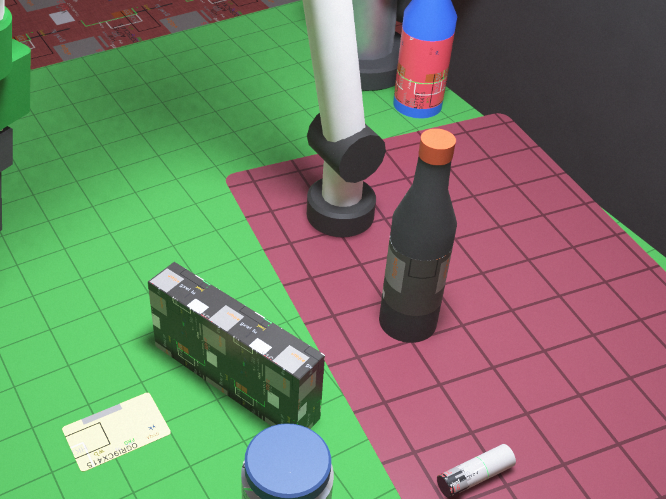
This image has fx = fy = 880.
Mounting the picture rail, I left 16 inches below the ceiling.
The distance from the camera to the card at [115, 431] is 31 inches.
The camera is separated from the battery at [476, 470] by 30 inches.
